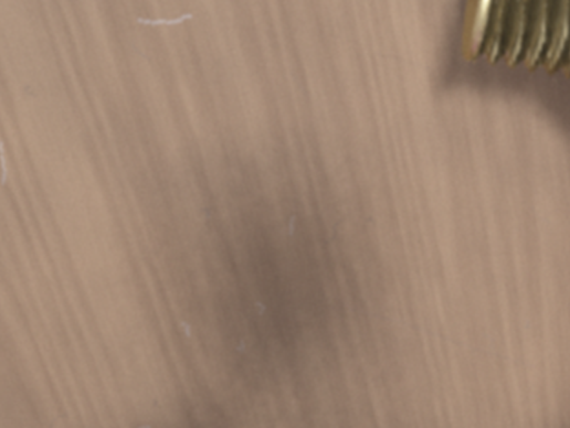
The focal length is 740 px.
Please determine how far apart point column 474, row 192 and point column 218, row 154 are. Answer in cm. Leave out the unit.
6.7
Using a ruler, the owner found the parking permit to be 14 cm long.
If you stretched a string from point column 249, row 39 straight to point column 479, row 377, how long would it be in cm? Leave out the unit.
11.4
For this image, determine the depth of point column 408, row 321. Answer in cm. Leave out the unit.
20.6
